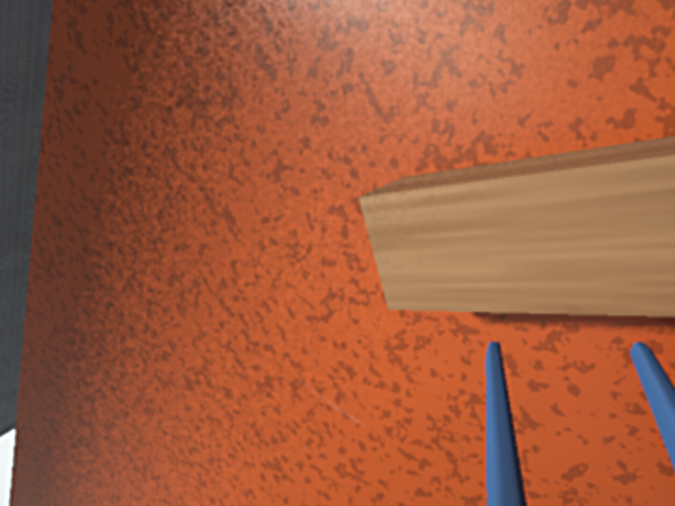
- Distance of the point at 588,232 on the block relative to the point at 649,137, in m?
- Approx. 0.033 metres.
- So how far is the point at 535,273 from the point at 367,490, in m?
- Approx. 0.169 metres.
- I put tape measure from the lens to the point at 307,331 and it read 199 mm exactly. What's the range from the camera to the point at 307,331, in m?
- 0.199 metres.
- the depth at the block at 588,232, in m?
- Approx. 0.09 metres.
